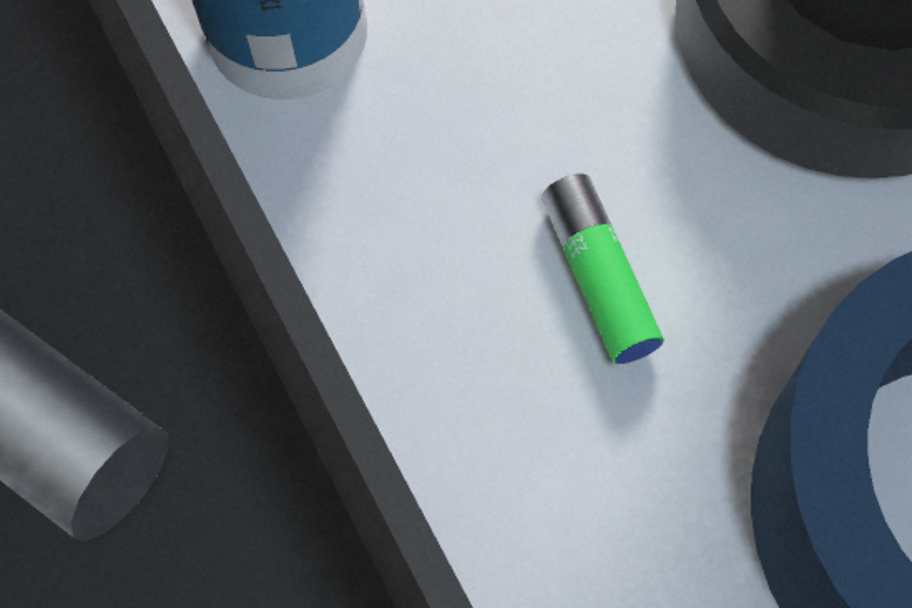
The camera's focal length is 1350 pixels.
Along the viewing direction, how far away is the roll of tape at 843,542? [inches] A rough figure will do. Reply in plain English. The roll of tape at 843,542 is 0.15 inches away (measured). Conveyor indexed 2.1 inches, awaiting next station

Roughly 11 inches. The 0.15 inches figure must have the wrong number or unit.

